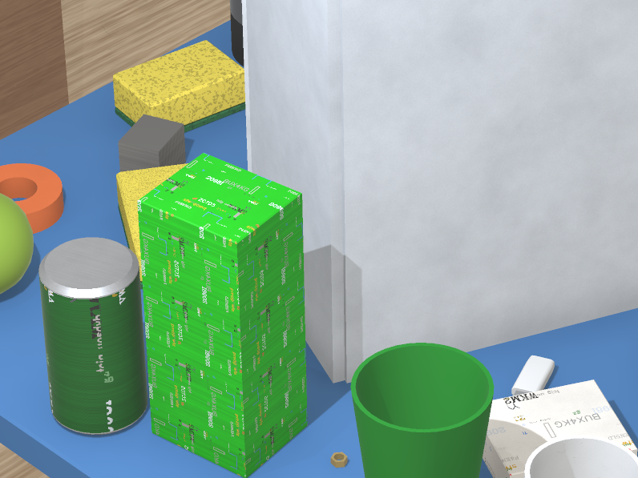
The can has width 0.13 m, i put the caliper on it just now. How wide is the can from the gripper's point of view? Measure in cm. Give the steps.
True size ≈ 13.0 cm (given)
There's nothing to calculate: the width is 13.0 cm.
